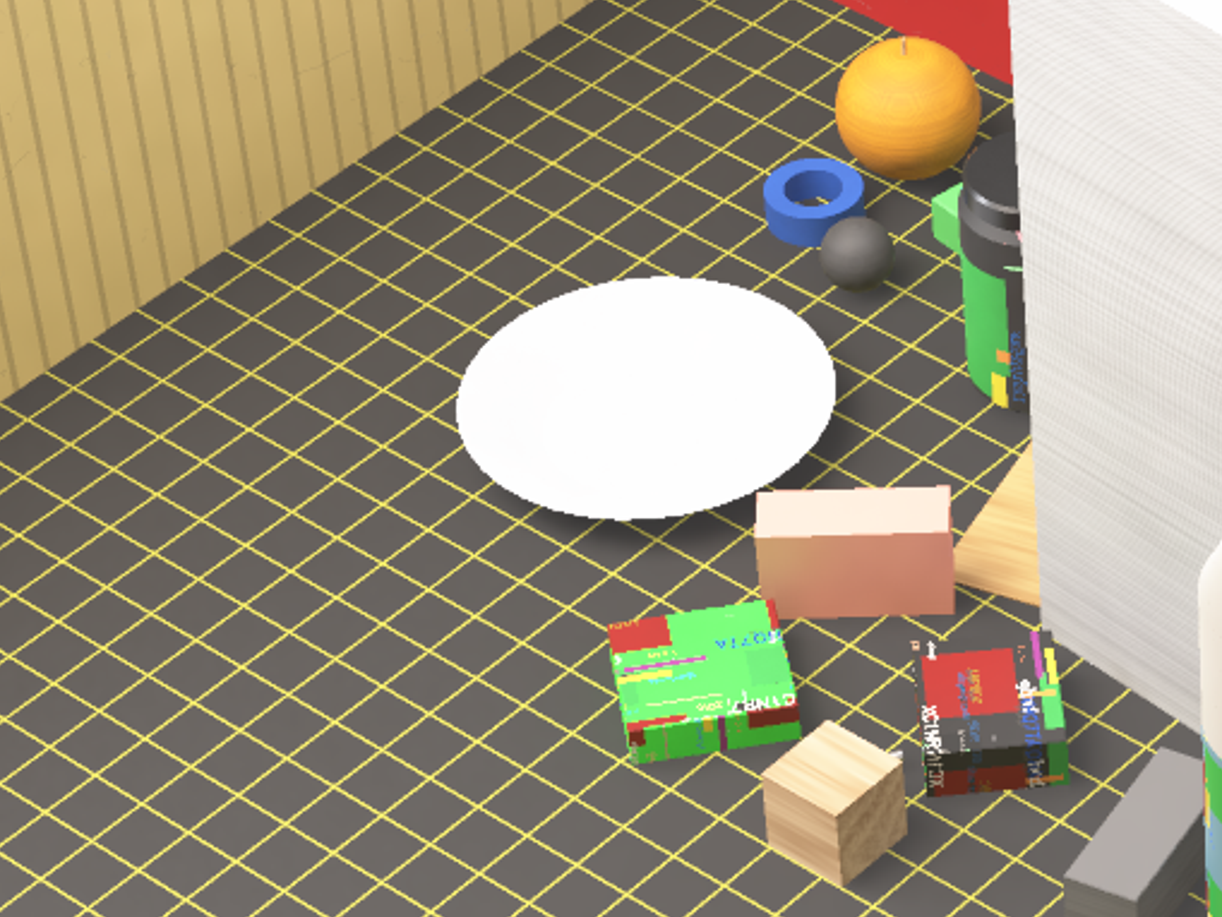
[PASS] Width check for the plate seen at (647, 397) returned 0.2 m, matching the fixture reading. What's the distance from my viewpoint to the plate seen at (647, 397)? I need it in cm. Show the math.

True span = 20.0 cm (from the question)
Edge pixels: (459, 398), (834, 398)
Span in the image = 834 - 459 = 375 px
Focal length ≈ 5690 px
Distance = focal length * true span / span in the image = 5690 * 20.0 / 375 = 303.5 cm
